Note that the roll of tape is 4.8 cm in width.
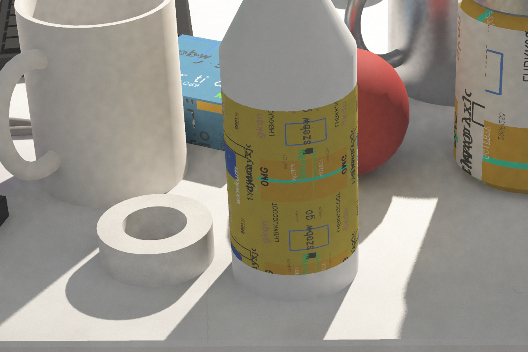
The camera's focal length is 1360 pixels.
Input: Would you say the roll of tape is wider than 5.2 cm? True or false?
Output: false
